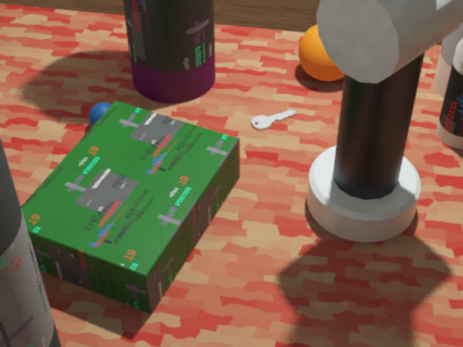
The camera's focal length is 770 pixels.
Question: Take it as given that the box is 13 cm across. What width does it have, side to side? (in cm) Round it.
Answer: 13

